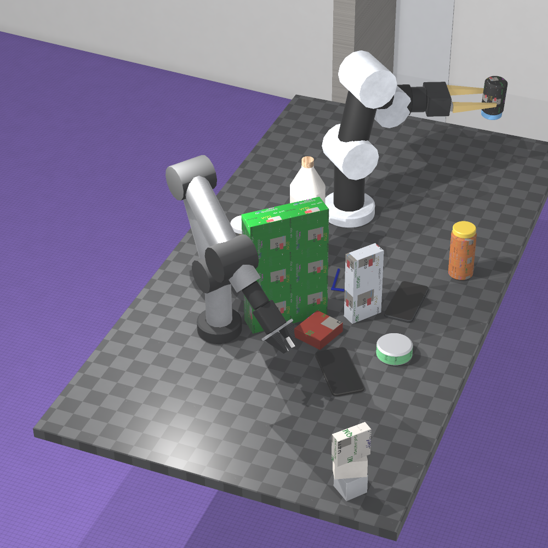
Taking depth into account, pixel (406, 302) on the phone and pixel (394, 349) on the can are 0.22 metres apart.
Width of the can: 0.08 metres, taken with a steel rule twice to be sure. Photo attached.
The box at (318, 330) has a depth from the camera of 3.16 metres.
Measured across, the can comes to 0.08 metres.
